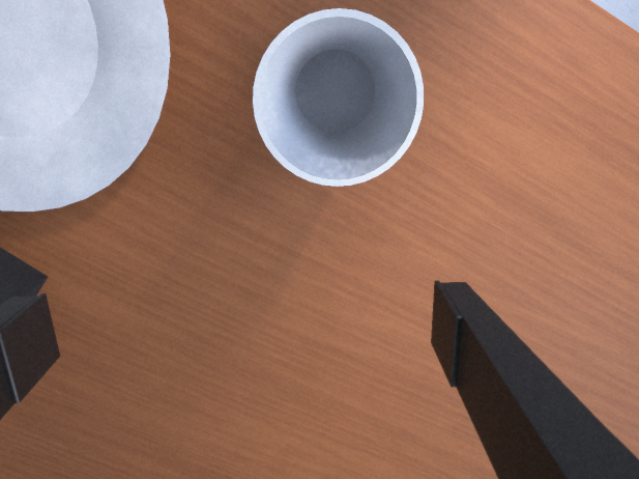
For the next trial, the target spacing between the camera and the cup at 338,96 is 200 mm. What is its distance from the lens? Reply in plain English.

The camera is separated from the cup at 338,96 by 279 mm.

